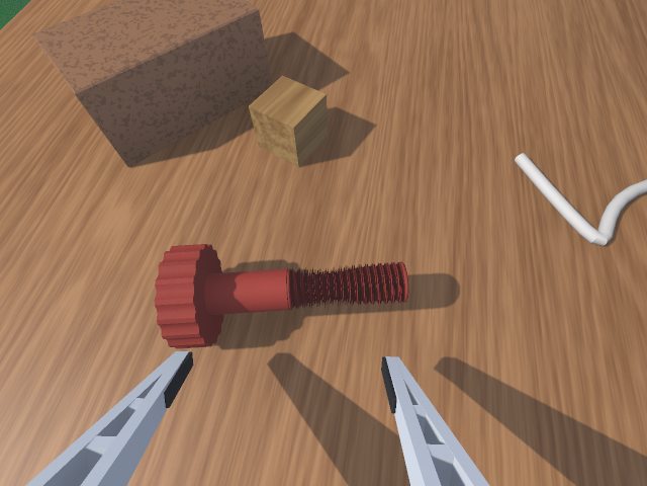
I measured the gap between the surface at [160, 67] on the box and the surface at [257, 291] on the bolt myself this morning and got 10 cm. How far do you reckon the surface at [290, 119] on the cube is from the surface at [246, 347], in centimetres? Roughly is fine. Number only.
9
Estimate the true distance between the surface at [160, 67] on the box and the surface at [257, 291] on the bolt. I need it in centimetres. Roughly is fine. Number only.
10
